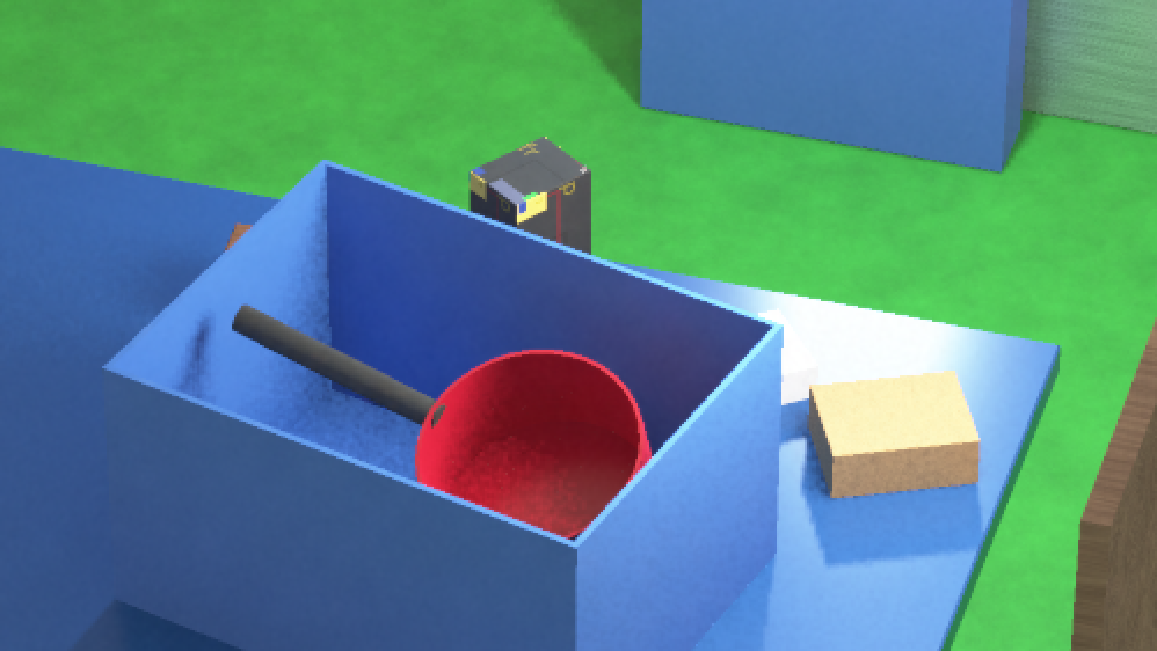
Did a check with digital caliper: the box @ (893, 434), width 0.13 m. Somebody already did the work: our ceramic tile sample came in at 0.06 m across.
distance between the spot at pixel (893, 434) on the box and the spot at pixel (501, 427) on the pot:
0.34 m
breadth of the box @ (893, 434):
0.13 m
